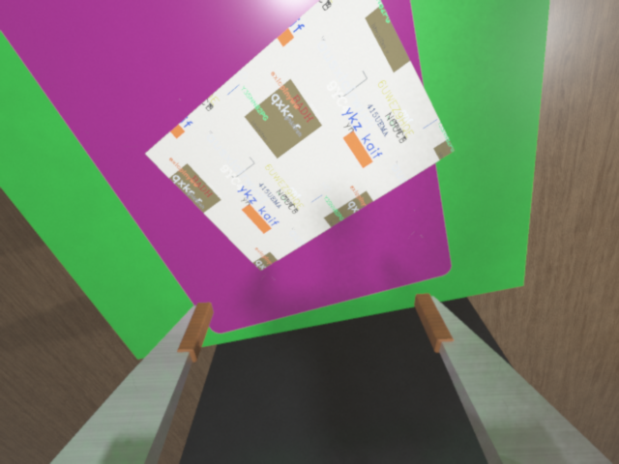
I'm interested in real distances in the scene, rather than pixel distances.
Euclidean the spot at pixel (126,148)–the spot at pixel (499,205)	465 millimeters
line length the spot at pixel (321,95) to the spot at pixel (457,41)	145 millimeters
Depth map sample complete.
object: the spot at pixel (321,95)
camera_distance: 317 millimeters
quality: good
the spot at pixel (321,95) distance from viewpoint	317 millimeters
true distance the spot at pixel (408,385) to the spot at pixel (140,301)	483 millimeters
